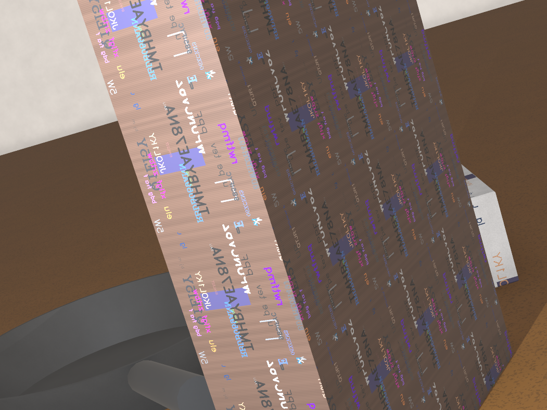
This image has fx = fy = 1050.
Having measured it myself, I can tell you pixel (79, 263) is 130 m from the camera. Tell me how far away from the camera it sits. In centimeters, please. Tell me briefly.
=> That 130 m doesn't fit this picture. I'd estimate 129.2 centimeters.
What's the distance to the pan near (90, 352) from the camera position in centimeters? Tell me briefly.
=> Somewhere near 87.4 centimeters.
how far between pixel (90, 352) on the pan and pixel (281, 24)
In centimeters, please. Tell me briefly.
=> Roughly 49.9 centimeters.
